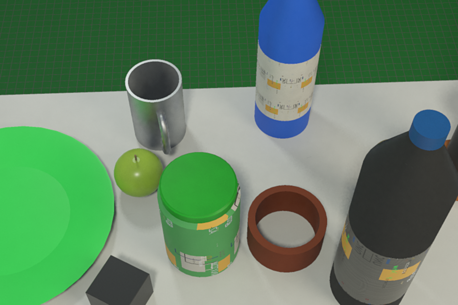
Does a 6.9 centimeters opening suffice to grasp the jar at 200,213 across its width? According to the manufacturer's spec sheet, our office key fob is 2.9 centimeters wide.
No

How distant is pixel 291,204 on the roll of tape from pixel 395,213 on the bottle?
approx 26.2 centimeters

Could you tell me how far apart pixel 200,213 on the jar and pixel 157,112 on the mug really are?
Roughly 19.2 centimeters in a straight line.

